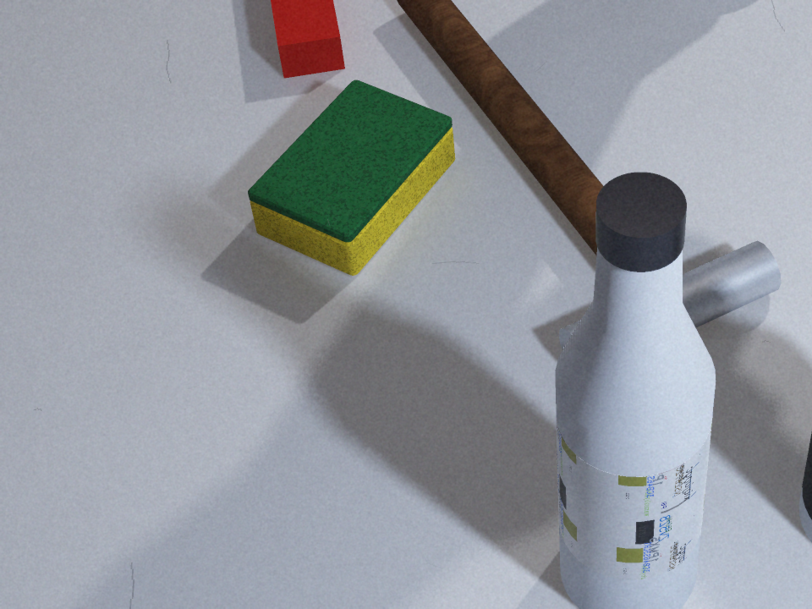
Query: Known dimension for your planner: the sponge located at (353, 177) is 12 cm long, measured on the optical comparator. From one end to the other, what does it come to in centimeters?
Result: 12
